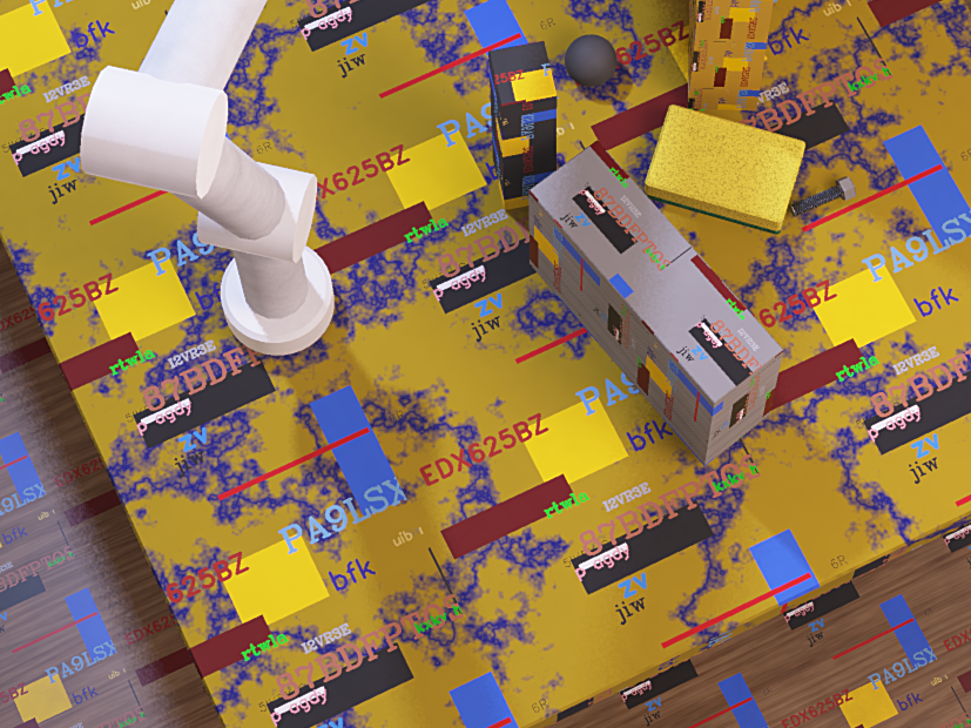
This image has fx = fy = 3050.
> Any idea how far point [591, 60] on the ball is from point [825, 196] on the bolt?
About 0.21m.
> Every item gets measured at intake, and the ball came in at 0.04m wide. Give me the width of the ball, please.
0.04m.
